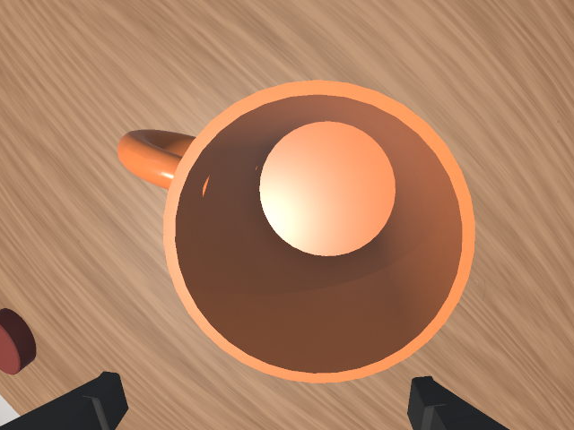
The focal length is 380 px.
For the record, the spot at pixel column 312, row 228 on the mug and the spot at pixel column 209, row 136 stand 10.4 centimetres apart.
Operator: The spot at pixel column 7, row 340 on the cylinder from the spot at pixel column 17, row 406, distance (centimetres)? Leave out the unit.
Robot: 10.3
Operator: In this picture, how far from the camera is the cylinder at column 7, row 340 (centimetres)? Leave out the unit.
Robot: 19.7
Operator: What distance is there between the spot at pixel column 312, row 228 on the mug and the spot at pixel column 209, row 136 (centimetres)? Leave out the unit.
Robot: 10.4
